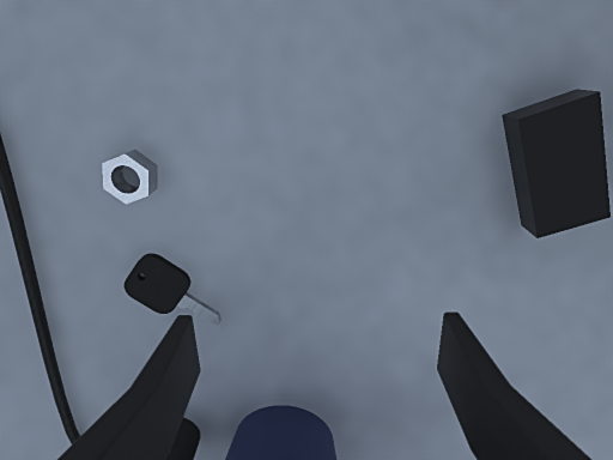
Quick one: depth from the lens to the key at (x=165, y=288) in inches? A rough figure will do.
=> 8
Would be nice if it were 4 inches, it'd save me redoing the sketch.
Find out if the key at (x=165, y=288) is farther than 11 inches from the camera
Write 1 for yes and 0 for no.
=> 0
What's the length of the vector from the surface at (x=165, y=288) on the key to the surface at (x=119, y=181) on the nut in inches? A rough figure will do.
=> 2
